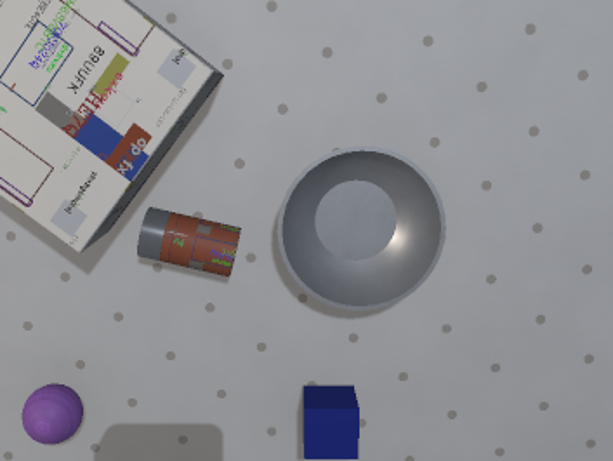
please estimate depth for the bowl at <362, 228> roughly 433 mm
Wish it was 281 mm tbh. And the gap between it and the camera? roughly 433 mm
